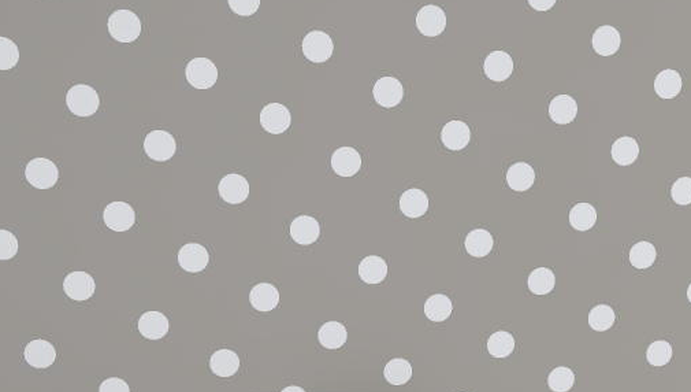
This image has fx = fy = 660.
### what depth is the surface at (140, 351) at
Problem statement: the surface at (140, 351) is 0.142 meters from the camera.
0.142 meters

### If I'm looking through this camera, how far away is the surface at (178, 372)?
0.143 meters

